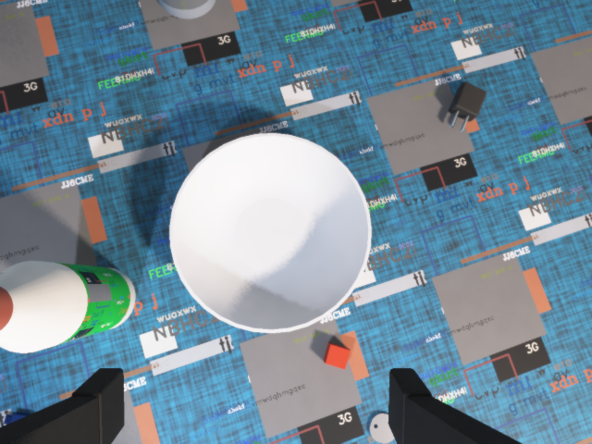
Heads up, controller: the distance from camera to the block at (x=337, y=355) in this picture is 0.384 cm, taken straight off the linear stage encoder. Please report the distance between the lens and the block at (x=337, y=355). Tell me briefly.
That 0.384 cm doesn't fit this picture. I'd estimate 0.384 metres.
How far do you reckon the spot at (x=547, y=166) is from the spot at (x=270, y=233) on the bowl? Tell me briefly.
Straight line: 0.328 metres.
